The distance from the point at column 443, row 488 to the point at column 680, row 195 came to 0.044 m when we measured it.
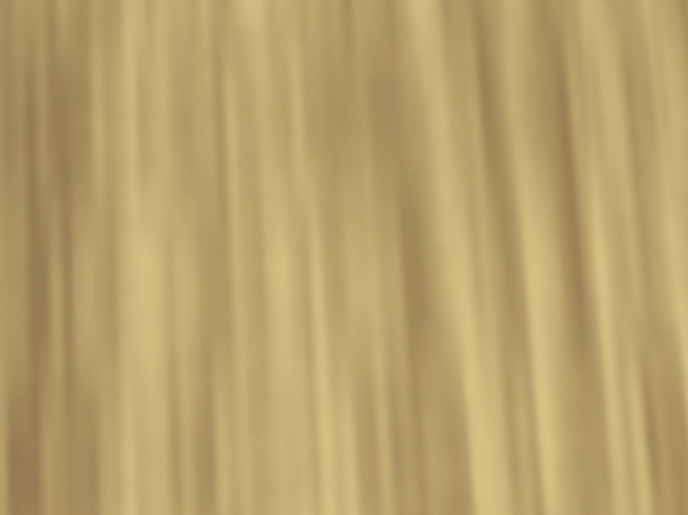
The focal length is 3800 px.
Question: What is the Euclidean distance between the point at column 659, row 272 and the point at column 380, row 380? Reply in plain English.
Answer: 0.033 m

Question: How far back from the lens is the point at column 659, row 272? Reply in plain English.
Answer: It's 0.416 m away.

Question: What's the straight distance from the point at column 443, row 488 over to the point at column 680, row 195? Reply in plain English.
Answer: Straight line: 0.044 m.

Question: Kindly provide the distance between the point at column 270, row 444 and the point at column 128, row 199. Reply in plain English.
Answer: Straight line: 0.034 m.

